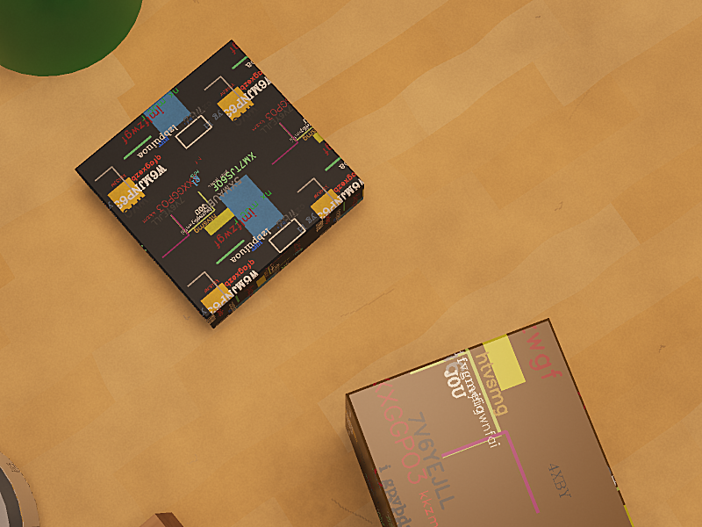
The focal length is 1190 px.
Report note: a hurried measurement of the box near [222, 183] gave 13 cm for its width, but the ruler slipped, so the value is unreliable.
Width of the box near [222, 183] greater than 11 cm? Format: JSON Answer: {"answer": false}
